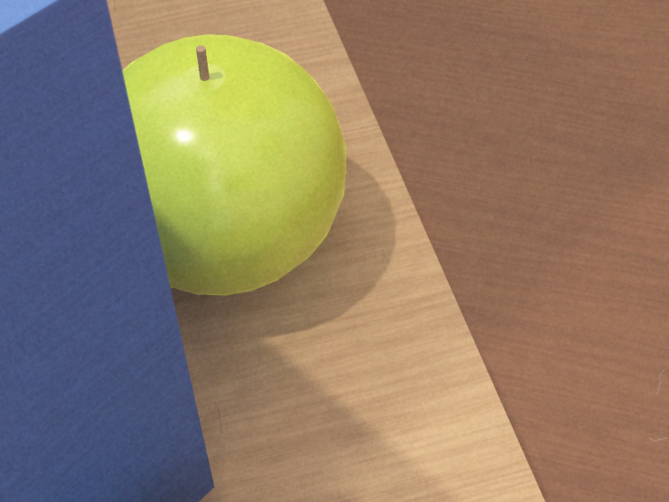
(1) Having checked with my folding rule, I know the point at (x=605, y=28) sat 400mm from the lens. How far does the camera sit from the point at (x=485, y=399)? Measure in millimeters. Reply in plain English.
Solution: 300mm.
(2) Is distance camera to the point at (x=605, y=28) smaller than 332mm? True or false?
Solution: false
